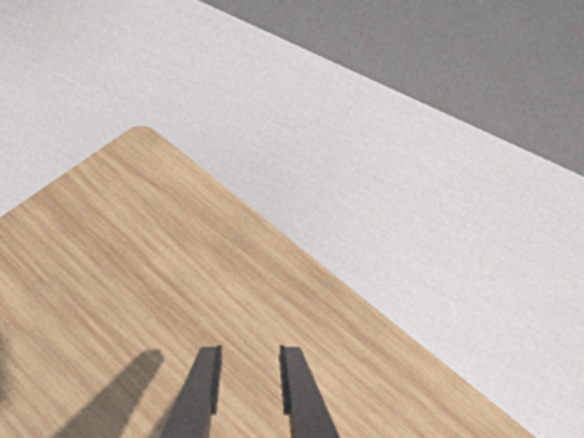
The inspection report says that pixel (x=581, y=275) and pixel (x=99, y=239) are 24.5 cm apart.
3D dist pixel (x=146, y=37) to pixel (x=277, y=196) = 14 cm
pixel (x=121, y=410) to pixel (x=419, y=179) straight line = 19.4 cm
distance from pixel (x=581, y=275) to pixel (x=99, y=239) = 24.5 cm
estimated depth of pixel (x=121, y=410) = 21.9 cm
